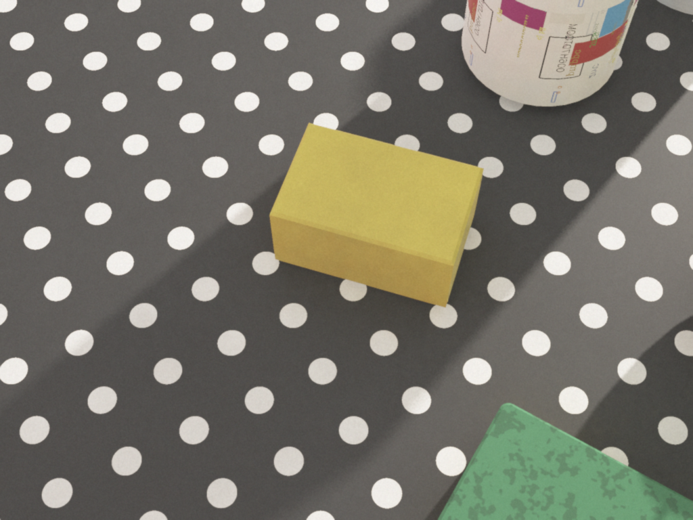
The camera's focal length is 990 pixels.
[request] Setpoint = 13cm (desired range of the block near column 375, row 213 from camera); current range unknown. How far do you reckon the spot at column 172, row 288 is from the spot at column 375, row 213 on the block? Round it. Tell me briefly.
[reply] About 8cm apart.
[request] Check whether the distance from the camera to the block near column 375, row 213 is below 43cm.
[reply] Yes.
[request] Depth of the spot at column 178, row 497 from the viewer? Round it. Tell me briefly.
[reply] Somewhere near 33cm.
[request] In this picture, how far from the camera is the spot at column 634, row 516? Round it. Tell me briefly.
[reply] Approximately 30cm.
